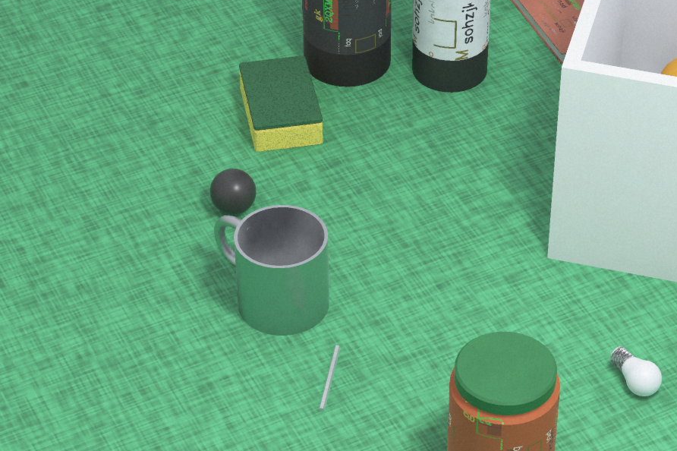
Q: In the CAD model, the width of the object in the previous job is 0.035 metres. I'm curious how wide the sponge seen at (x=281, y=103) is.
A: 0.07 metres
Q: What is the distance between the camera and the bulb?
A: 1.8 metres
